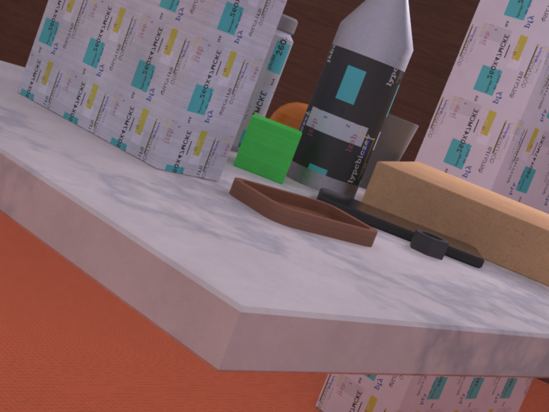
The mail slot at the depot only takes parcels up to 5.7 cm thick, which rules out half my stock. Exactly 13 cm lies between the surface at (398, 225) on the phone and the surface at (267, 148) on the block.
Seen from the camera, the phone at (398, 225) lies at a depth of 81.1 cm.
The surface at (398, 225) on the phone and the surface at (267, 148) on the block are 13 cm apart.
